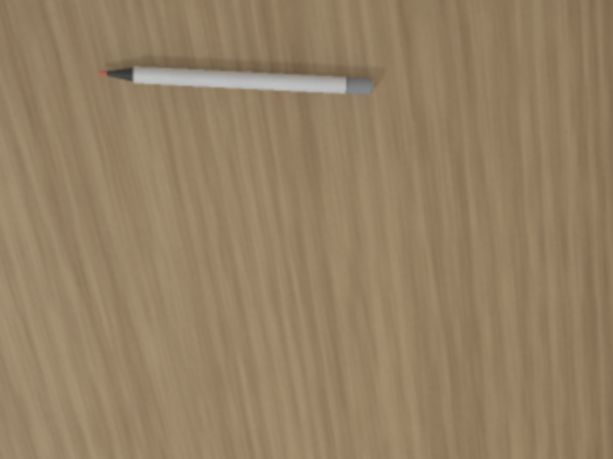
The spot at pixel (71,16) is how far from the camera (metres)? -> 0.35
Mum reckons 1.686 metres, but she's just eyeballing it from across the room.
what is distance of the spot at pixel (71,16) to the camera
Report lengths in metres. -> 0.35
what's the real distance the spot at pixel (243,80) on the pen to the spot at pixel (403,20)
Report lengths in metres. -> 0.077
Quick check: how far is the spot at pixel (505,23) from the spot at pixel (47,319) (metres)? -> 0.262
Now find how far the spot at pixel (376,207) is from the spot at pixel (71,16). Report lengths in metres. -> 0.166
